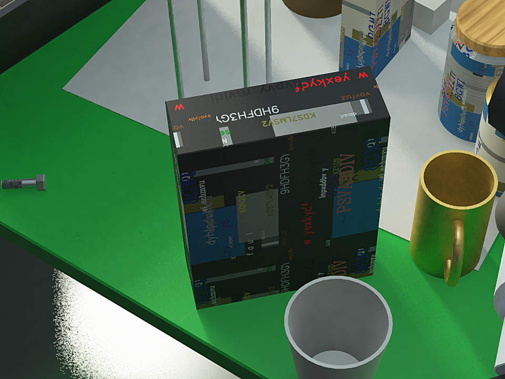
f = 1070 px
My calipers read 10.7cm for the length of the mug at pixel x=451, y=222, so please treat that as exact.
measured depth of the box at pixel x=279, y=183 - 75cm
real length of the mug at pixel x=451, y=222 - 10.7cm
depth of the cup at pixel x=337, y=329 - 80.5cm
